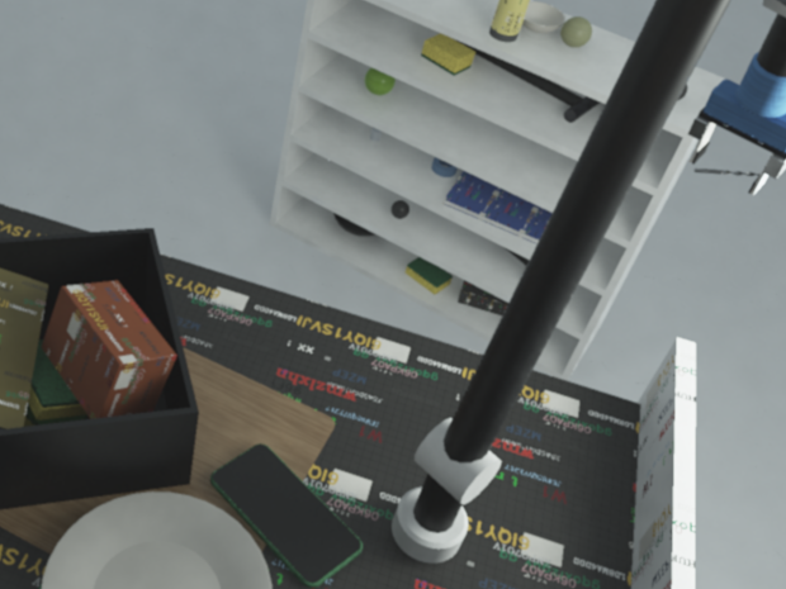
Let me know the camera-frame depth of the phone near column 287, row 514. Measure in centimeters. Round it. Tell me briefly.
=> Somewhere near 101 cm.
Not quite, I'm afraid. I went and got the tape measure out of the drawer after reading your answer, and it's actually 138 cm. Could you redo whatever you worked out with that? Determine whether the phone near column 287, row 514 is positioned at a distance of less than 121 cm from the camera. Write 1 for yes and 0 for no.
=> 0
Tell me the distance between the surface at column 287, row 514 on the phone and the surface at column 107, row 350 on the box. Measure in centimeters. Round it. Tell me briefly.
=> I get 34 cm.
